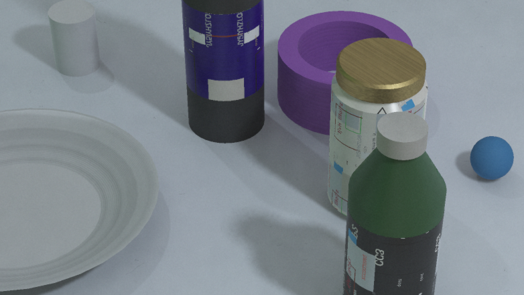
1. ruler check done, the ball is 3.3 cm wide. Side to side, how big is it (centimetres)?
3.3 cm
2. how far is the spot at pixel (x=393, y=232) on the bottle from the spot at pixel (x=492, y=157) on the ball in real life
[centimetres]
about 20.3 cm
